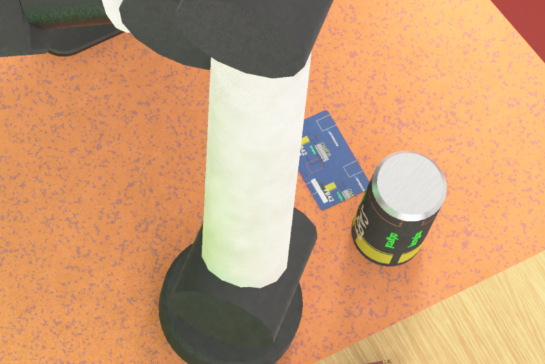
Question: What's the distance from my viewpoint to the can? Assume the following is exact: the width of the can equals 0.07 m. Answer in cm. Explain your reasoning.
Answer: True size = 7.0 cm (as stated)
Endpoints: (364, 193), (432, 223)
Size in pixels = √((432 - 364)² + (223 - 193)²) = 74 px
Focal length ≈ 2860 px
Distance = focal length · true size / size in pixels = 2860 · 7.0 / 74 = 270.5 cm
